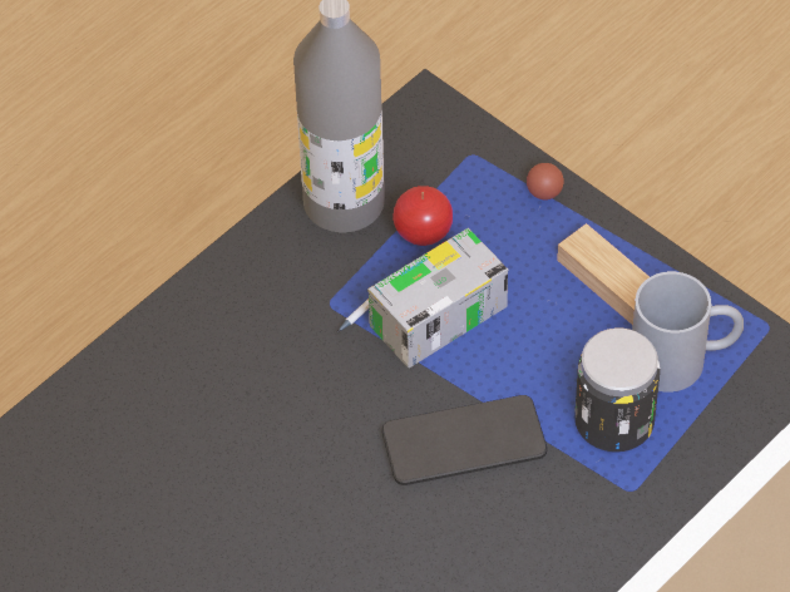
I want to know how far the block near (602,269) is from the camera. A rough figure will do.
9 feet
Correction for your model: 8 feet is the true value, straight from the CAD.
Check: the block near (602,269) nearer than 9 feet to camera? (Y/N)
Y
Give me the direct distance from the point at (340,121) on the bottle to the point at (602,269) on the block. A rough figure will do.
1 foot
